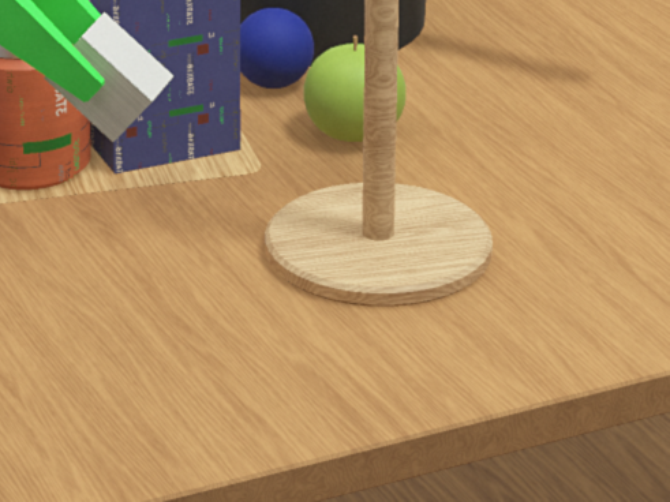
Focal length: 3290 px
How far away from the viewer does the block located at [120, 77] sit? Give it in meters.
It's roughly 1.75 metres from the lens.

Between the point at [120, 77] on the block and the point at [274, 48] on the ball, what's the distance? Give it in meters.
About 0.55 metres.

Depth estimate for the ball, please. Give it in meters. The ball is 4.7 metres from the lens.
That's given as 4.7 metres.

